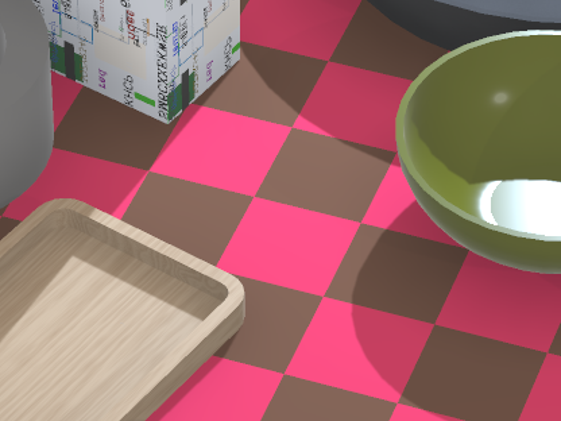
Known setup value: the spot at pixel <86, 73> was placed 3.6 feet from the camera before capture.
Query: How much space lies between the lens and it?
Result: The depth is 3.6 feet.
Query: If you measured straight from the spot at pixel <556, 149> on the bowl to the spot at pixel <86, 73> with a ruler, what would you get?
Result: 0.5 feet
